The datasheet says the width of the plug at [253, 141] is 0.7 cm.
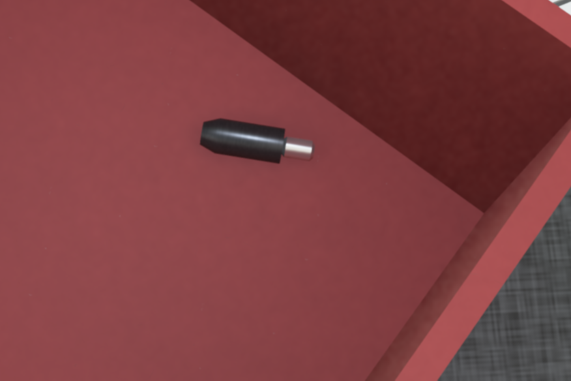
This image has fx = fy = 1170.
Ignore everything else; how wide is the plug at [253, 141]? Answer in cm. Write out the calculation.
Real size = 0.7 cm (from the question)
There's nothing to calculate: the width is 0.7 cm.
